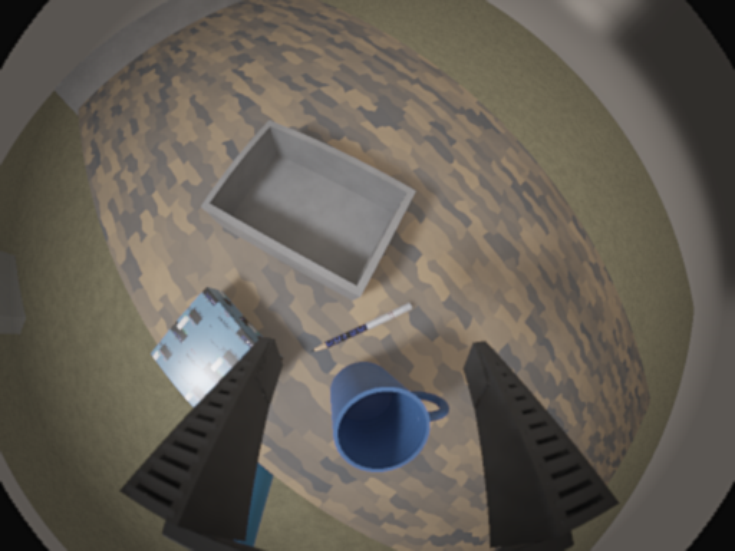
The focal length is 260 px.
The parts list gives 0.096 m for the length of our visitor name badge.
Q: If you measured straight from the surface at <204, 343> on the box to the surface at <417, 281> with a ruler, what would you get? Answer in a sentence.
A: They're about 0.25 m apart.
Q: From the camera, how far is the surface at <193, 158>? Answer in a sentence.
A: It's roughly 0.292 m from the lens.
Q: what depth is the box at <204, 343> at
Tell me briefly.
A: 0.222 m, roughly.
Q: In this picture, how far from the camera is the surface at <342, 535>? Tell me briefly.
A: Maybe 0.879 m.
